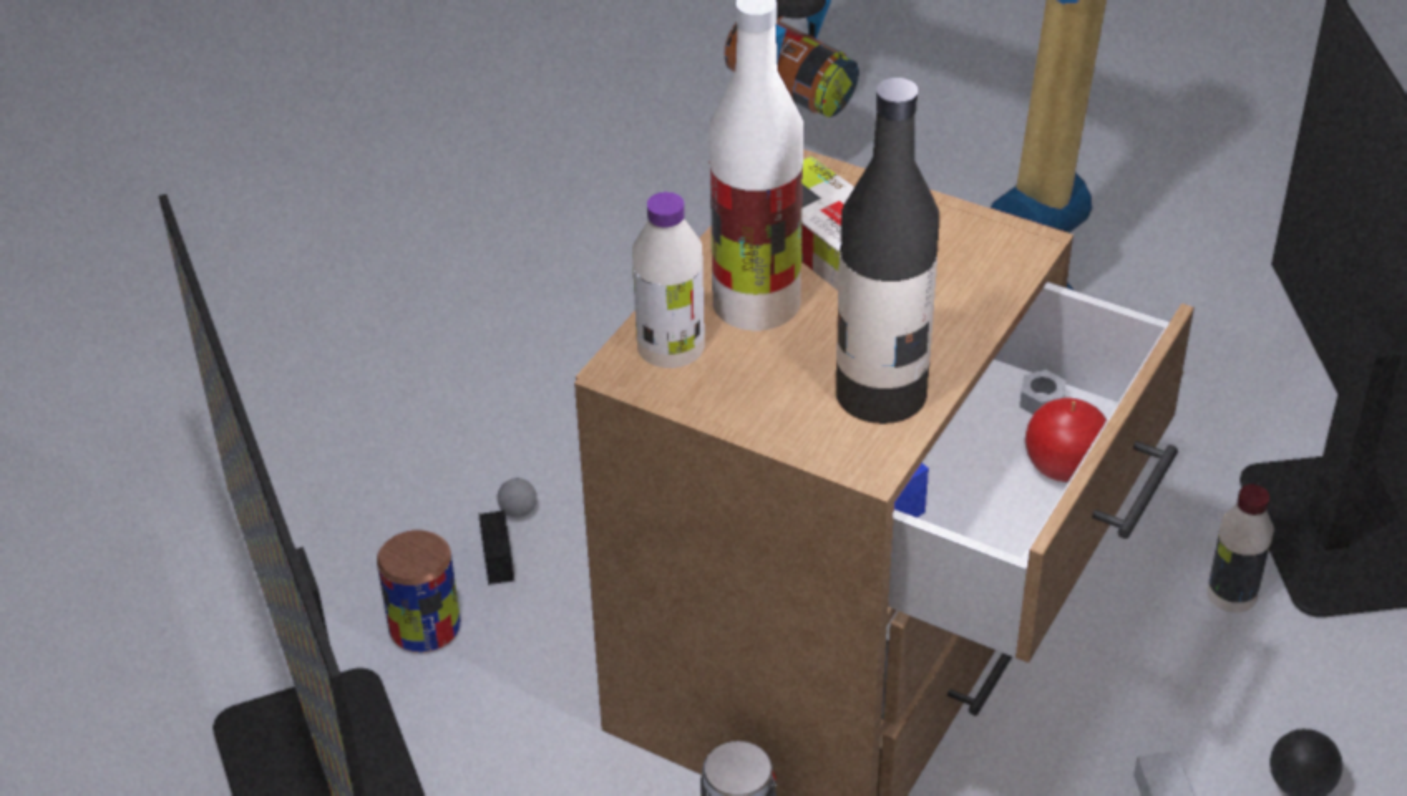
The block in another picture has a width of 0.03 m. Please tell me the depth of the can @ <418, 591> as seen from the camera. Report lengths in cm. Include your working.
True span ≈ 7.1 cm
Opposite edges: (384, 597), (456, 585)
Span in the image = √((456 − 384)² + (597 − 585)²) = 73 px
Focal length ≈ 2170 px
Distance = focal length × true span / span in the image = 2170 × 7.1 / 73 = 211.1 cm
